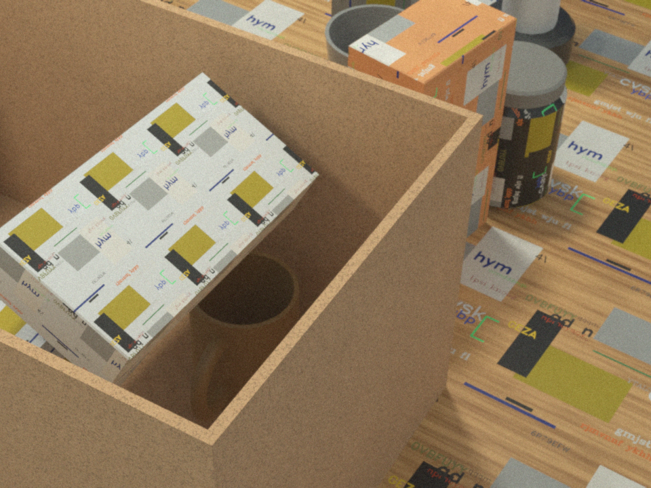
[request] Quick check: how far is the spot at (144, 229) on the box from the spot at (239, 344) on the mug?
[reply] About 137 millimeters.
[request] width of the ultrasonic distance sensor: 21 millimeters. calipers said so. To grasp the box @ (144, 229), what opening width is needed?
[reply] About 92 millimeters.
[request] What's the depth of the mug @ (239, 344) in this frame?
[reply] About 761 millimeters.
